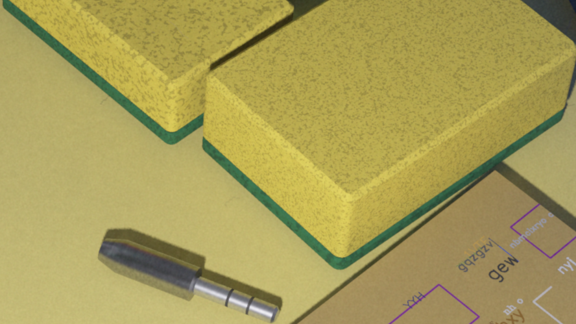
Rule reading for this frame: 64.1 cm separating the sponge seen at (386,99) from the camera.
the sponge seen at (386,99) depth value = 64.1 cm.
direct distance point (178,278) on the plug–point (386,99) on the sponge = 7.9 cm.
